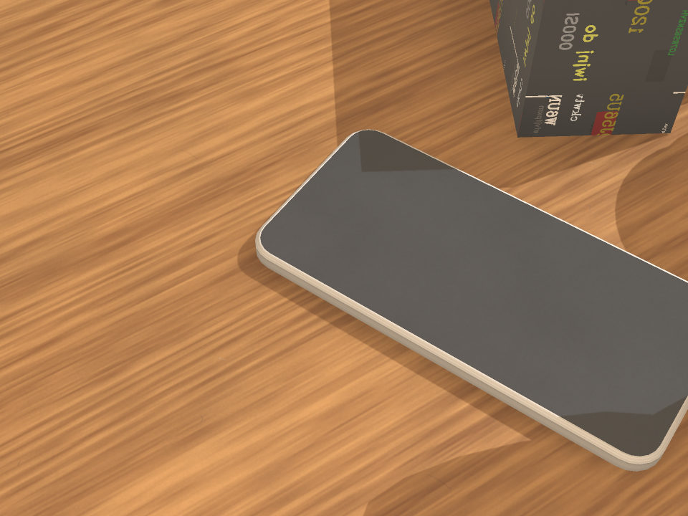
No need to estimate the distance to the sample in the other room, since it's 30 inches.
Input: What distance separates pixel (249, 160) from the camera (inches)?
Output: 16 inches.
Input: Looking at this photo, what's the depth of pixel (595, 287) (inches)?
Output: 14 inches.
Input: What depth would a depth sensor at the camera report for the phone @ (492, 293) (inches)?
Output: 14 inches.
